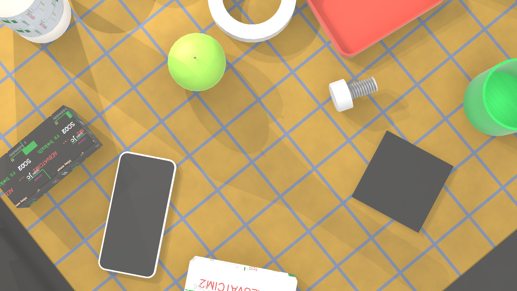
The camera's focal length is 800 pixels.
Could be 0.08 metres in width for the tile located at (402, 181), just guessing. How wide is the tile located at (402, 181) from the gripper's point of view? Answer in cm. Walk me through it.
Depth ≈ 101.0 cm
Opposite edges: (369, 163), (435, 199)
Size in pixels = √((435 − 369)² + (199 − 163)²) = 75 px
Actual size = depth × size in pixels / focal length = 101.0 × 75 / 800 = 9.5 cm
